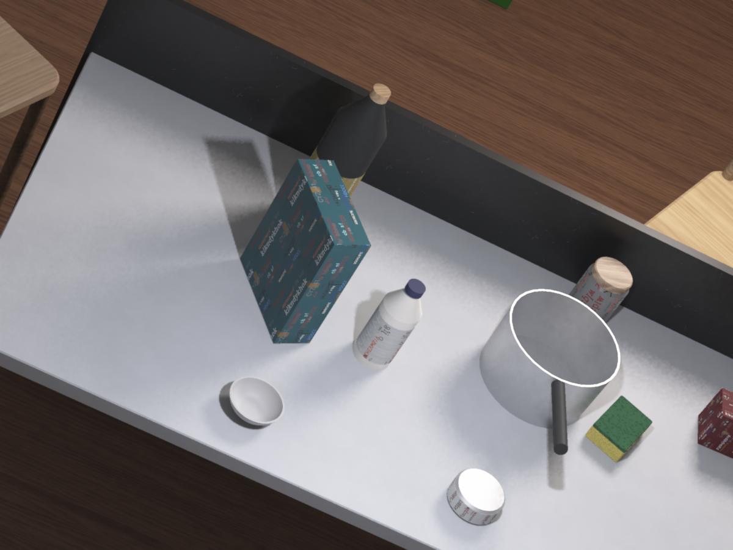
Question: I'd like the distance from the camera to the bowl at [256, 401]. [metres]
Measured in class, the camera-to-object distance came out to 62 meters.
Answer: That 62 meters doesn't fit this picture. I'd estimate 3.11 meters.

